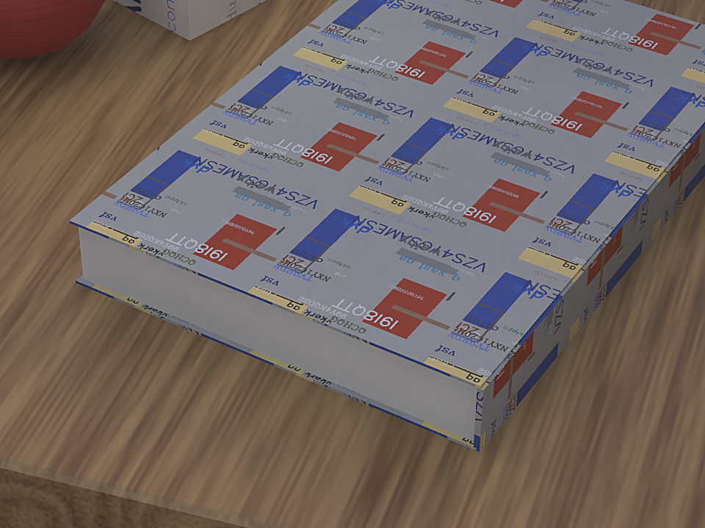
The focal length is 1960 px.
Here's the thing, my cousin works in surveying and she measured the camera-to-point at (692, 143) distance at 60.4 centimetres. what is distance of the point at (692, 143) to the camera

60.4 centimetres.

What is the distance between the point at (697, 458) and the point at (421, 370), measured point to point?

Approximately 7.8 centimetres.

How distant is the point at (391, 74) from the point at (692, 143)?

Approximately 9.9 centimetres.

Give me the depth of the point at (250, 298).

Approximately 54.7 centimetres.

